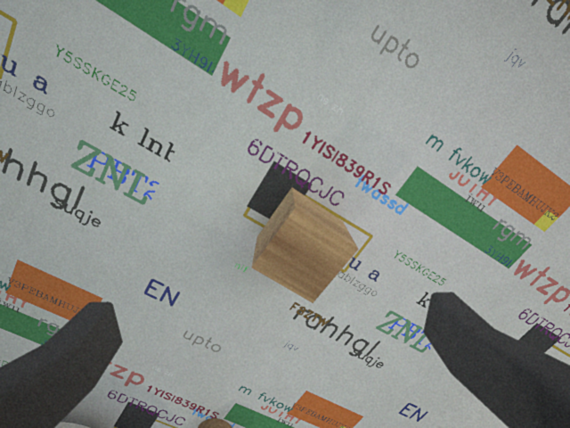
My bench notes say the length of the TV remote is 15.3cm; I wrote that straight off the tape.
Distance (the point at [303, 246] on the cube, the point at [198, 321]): 10.8cm
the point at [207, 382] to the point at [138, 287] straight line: 9.2cm
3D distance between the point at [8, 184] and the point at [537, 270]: 33.1cm
